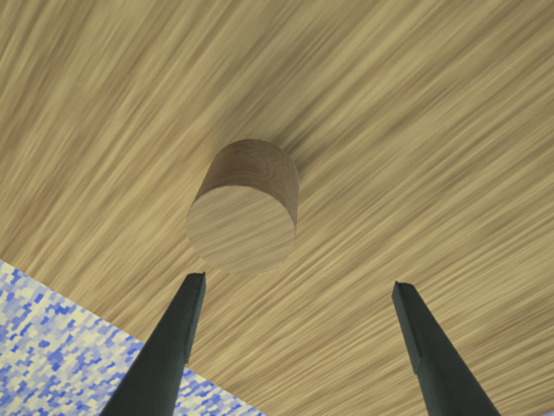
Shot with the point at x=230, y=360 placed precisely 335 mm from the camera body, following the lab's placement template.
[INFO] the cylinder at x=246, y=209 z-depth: 192 mm
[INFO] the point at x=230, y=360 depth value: 335 mm
